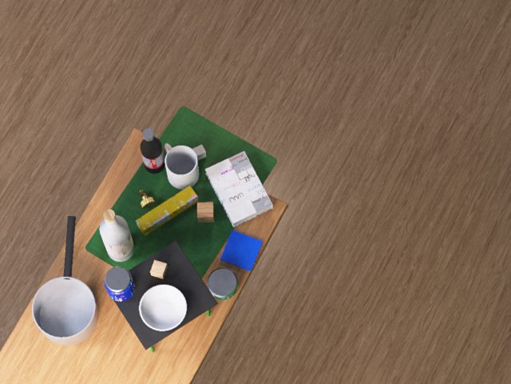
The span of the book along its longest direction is 0.6 ft.
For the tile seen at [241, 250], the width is 0.3 ft.
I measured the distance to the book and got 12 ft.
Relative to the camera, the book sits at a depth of 12 ft.
